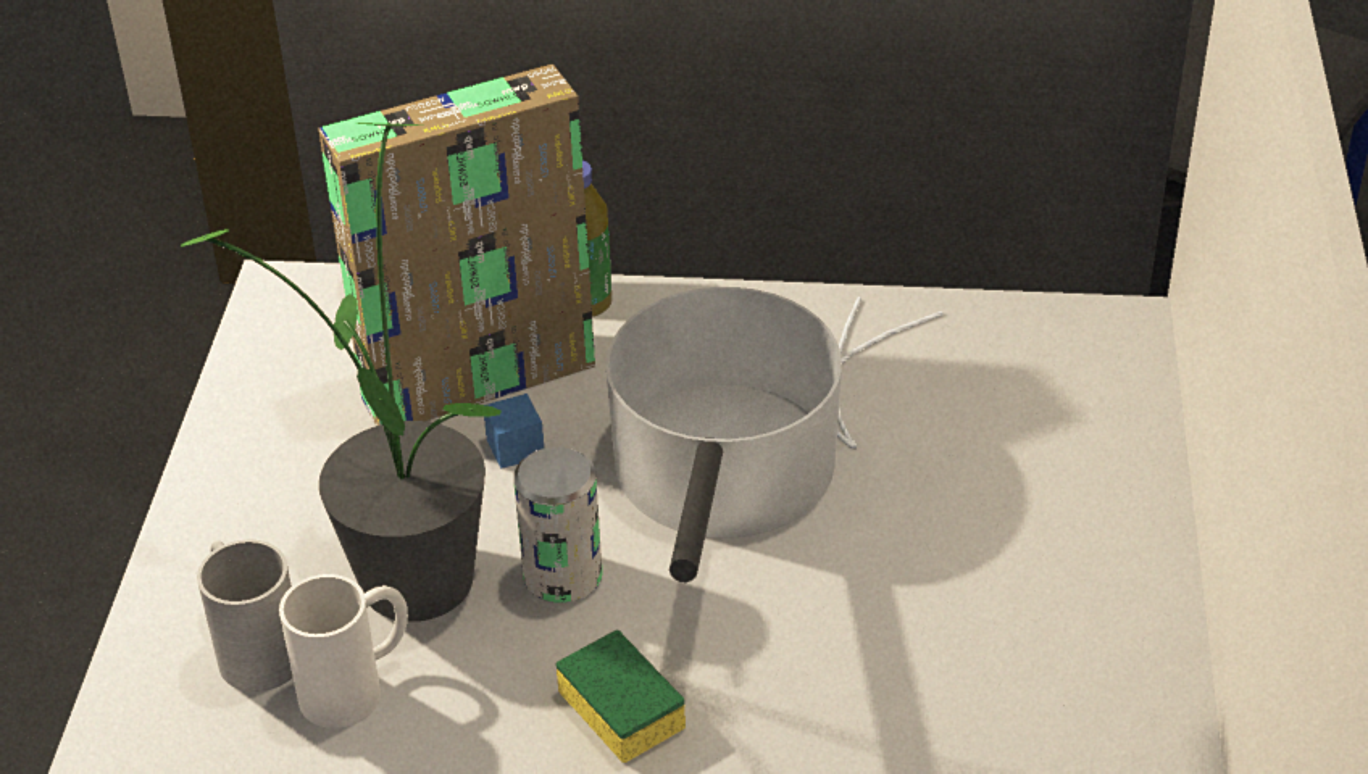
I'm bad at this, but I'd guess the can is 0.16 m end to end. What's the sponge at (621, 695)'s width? 0.07 m
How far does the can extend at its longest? 0.13 m
